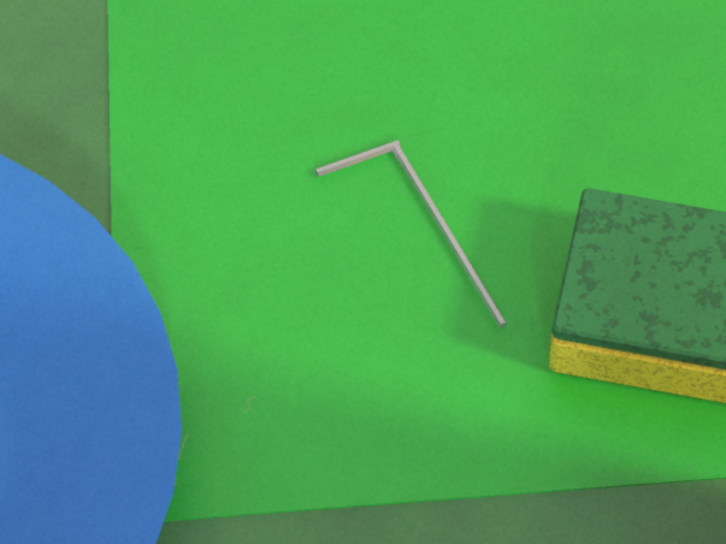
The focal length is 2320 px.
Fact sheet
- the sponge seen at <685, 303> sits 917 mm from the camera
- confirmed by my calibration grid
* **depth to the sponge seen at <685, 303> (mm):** 917
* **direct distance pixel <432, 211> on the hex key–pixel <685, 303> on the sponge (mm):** 124
